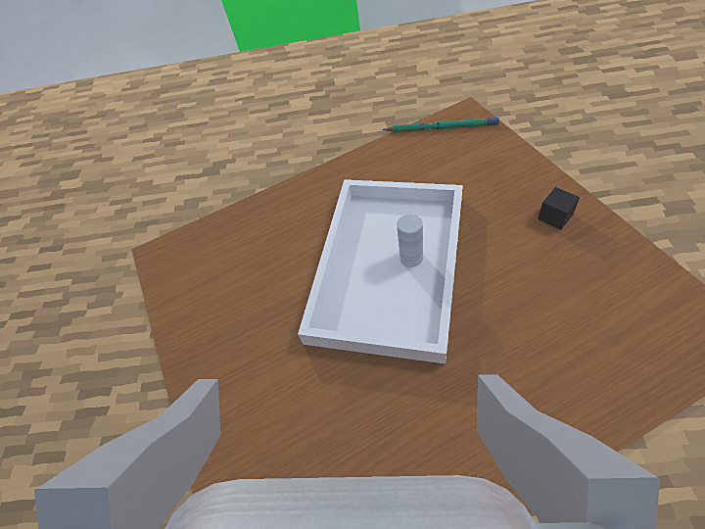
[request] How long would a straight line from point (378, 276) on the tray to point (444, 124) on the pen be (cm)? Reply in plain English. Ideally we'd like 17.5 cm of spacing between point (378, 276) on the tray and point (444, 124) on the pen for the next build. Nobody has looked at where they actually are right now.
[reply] 23.1 cm or so.
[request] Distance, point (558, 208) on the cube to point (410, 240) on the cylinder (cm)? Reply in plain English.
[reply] They're about 15 cm apart.
